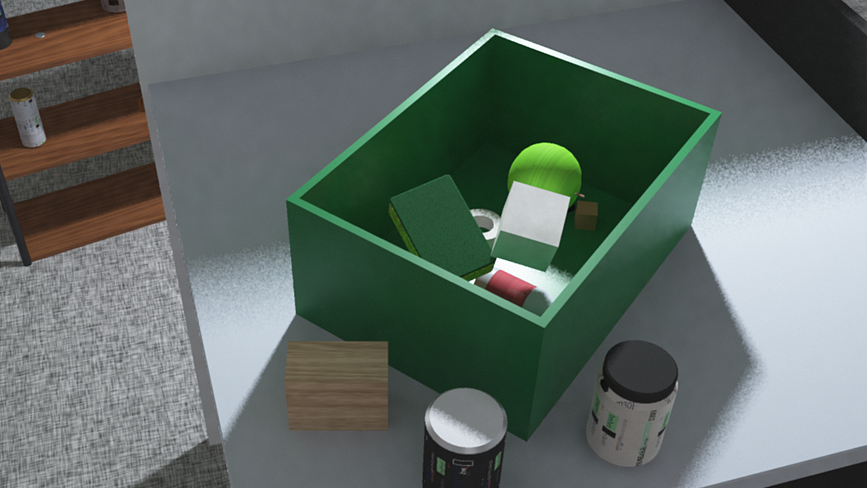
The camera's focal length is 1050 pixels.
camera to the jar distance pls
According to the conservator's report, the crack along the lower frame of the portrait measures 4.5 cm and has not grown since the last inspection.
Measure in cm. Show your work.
Actual size ≈ 12.7 cm
Edge pixels: (616, 465), (647, 342)
Size in the image = √((647 − 616)² + (465 − 342)²) = 127 px
Depth = focal length × actual size / size in the image = 1050 × 12.7 / 127 = 105.0 cm
